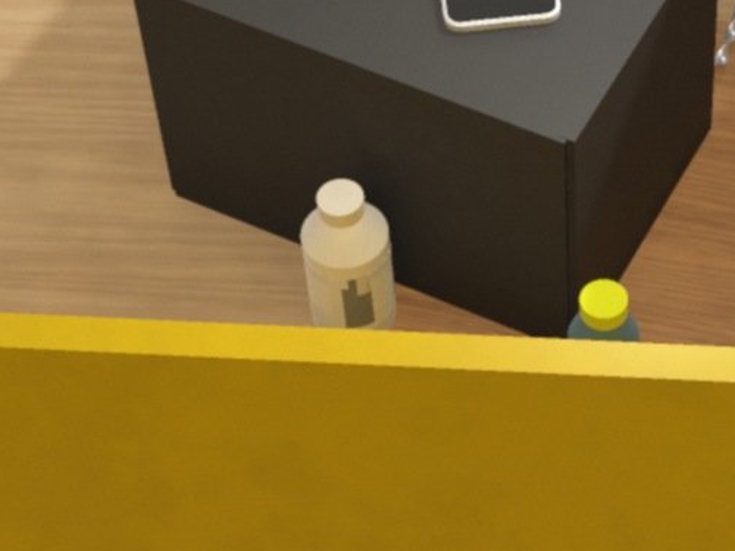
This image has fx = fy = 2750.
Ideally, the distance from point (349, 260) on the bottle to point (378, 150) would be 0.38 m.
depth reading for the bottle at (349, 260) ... 1.78 m.
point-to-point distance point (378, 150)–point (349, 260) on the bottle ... 0.07 m.
